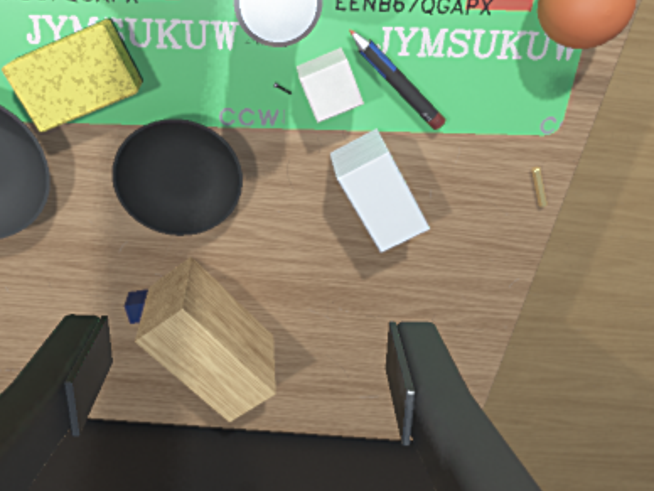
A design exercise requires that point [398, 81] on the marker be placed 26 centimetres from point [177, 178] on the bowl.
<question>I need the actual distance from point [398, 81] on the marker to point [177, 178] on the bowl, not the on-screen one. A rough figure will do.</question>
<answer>21 centimetres</answer>
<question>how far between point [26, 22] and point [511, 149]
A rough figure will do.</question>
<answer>43 centimetres</answer>
